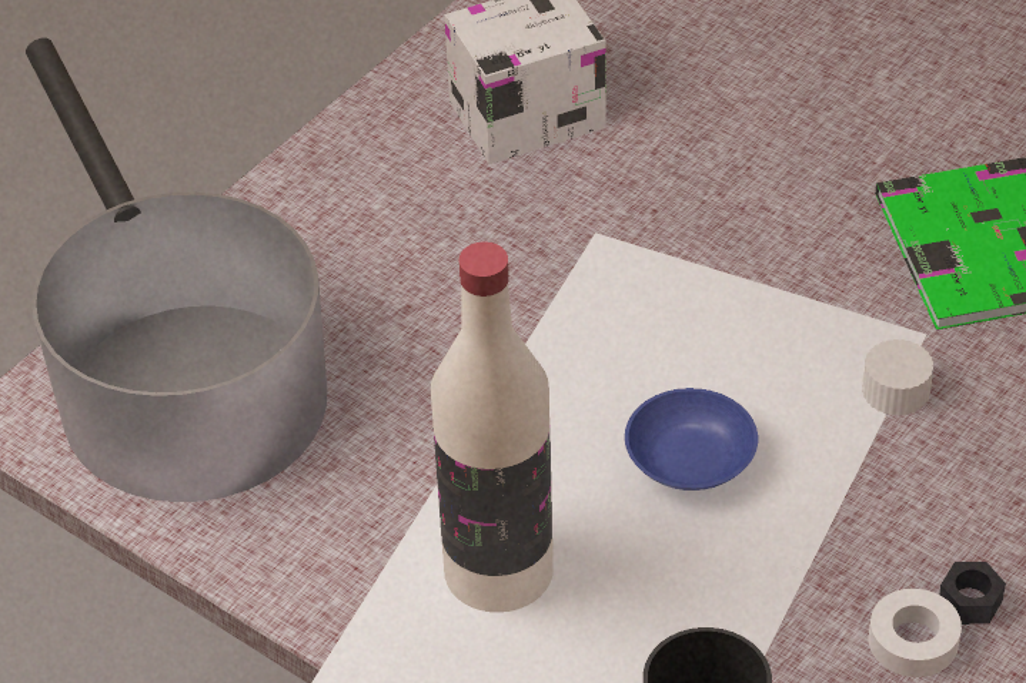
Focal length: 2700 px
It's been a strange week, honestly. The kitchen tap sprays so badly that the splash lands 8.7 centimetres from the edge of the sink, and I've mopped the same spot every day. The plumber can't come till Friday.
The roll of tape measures 6 centimetres across.
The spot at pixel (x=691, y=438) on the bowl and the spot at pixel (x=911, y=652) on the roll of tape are 25 centimetres apart.
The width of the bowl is 9 centimetres.
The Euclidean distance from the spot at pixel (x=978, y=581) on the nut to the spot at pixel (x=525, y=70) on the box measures 55 centimetres.
